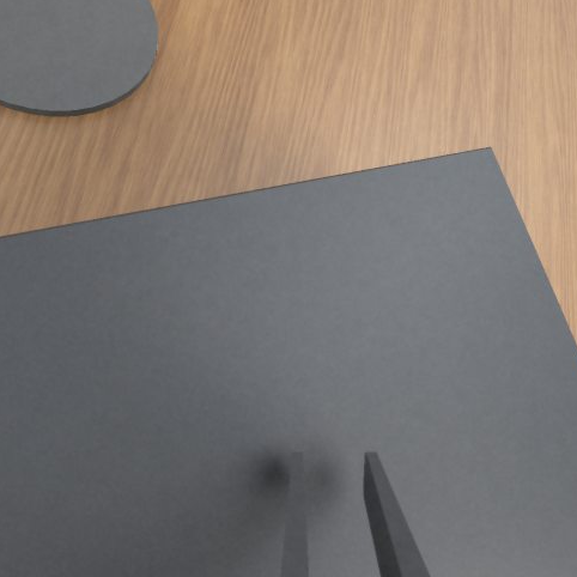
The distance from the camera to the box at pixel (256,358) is 11.7 centimetres.
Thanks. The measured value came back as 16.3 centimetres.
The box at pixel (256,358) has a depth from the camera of 16.3 centimetres.
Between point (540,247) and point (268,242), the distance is 27.1 centimetres.
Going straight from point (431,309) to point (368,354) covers 3.4 centimetres.
